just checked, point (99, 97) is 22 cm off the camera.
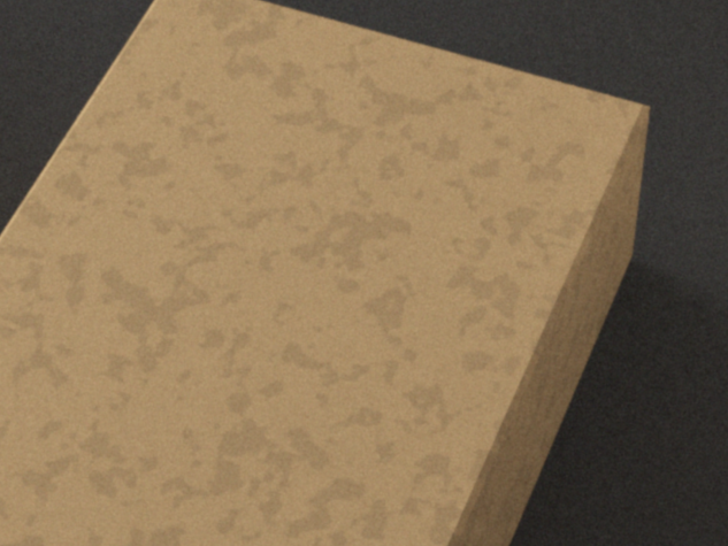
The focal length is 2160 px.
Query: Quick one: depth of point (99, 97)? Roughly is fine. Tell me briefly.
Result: I'll go with the given 22 cm.
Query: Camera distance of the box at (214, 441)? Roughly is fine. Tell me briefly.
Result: That's 19 cm.
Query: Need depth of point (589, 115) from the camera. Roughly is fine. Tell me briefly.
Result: The camera is 22 cm from point (589, 115).
